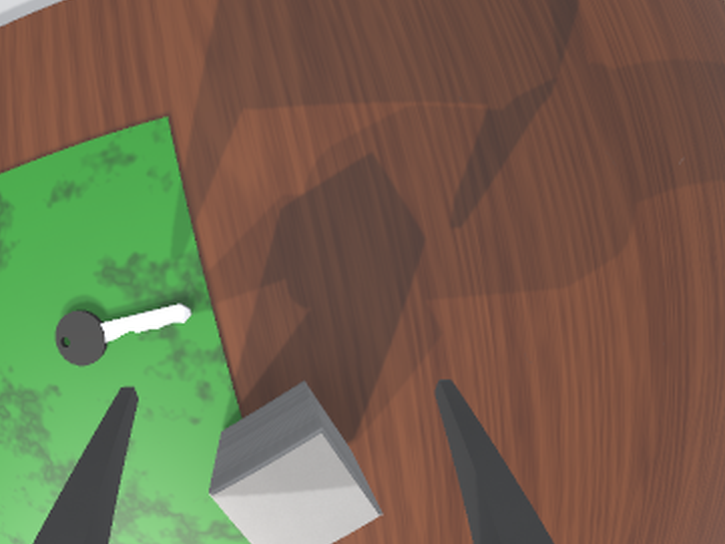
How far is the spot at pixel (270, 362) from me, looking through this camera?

154 millimetres

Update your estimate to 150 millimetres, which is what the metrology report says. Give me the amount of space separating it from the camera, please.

150 millimetres

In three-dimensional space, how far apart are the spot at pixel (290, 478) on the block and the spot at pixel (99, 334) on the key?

84 millimetres

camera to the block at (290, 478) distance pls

104 millimetres

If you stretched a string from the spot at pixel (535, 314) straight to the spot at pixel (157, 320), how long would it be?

148 millimetres

